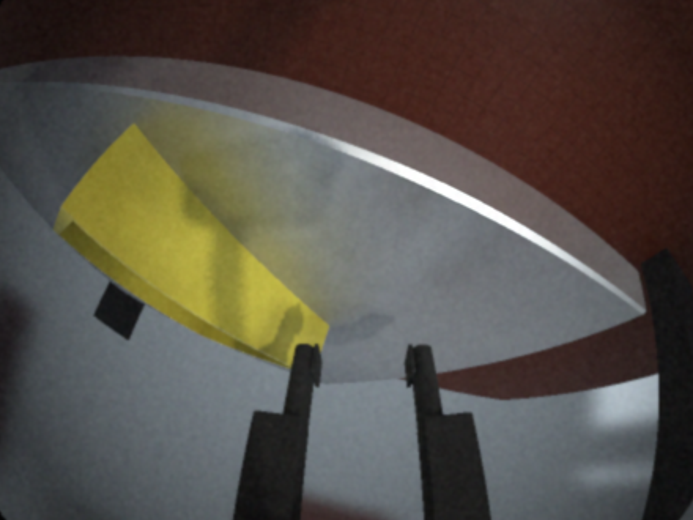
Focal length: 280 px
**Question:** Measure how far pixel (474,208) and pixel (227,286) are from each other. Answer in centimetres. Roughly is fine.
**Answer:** 12 centimetres

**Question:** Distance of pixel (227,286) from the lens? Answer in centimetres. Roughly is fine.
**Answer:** 14 centimetres

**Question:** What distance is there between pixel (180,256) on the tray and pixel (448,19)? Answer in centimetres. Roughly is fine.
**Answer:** 66 centimetres

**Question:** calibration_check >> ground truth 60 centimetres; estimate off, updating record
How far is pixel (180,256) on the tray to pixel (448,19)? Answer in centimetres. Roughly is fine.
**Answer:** 60 centimetres

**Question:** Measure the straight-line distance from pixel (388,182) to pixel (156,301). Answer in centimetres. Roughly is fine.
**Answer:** 25 centimetres

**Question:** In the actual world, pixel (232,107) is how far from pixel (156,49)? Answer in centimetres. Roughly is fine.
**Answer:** 96 centimetres

